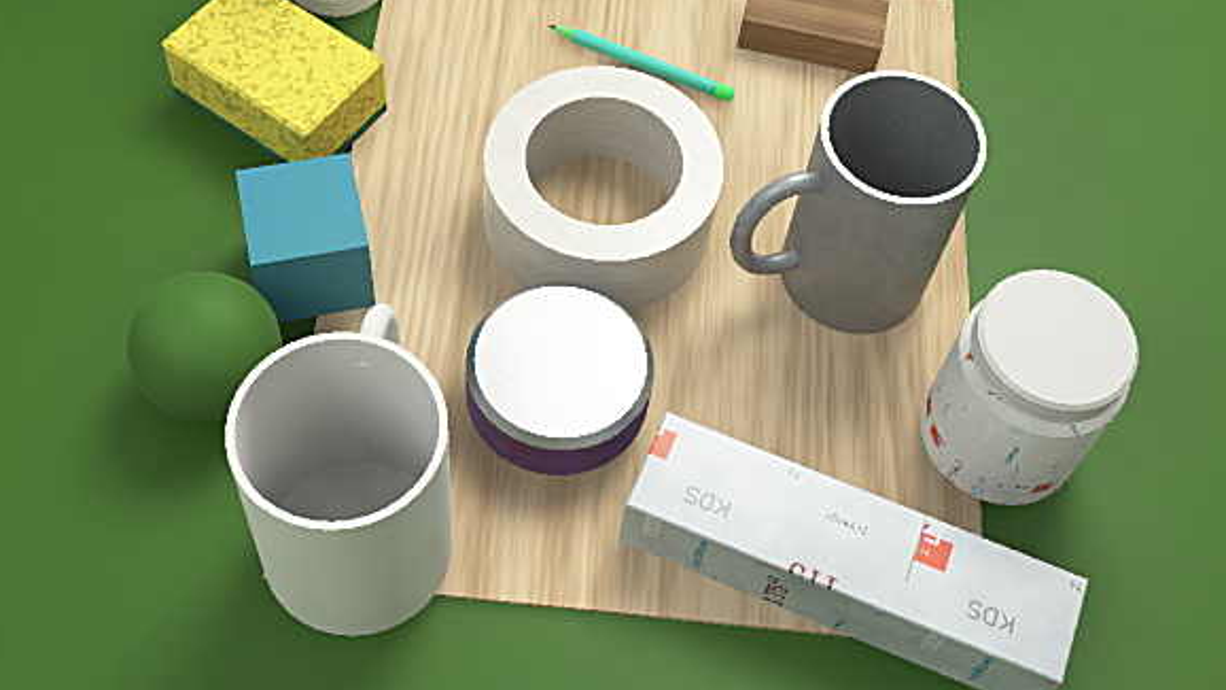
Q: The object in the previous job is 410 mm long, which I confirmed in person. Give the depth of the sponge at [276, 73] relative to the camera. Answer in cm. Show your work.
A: True size ~ 10.1 cm
Edge pixels: (191, 19), (363, 132)
Apparent size = sqrt((363 - 191)**2 + (132 - 19)**2) = 206 px
Focal length ~ 1550 px
Distance = focal length * true size / apparent size = 1550 * 10.1 / 206 = 76.0 cm
